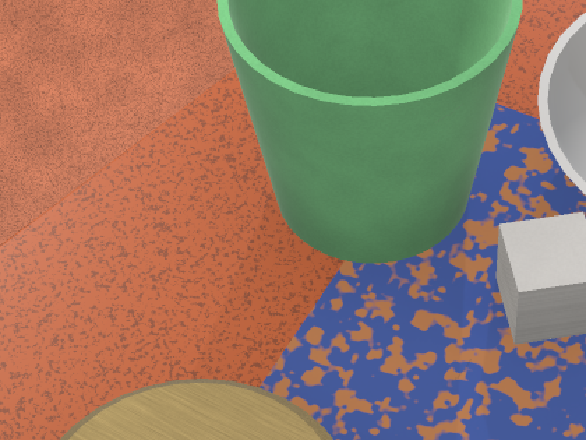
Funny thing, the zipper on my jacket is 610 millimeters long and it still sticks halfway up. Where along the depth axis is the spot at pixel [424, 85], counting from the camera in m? 0.613 metres.
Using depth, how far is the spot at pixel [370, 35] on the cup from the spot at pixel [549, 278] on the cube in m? 0.1 metres.
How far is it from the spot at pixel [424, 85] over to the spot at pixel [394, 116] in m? 0.087 metres.
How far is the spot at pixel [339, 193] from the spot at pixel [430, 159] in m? 0.029 metres.
